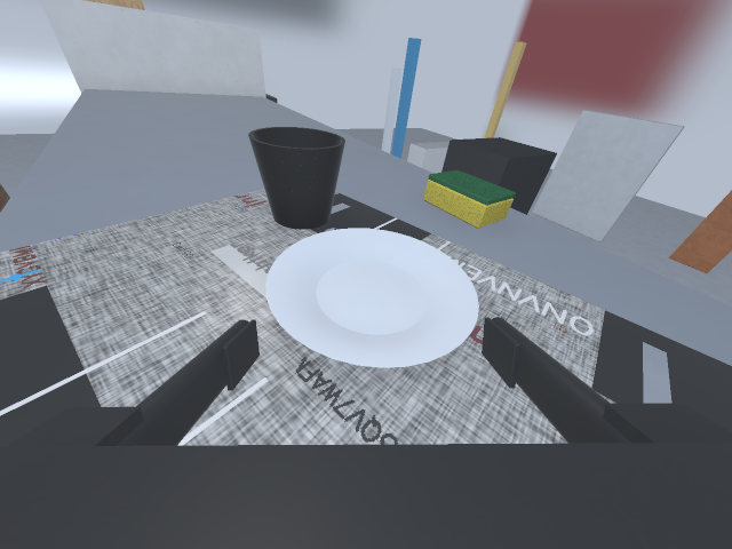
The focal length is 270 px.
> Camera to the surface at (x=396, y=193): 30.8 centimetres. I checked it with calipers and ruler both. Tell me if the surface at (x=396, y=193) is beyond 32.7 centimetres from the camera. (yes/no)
No
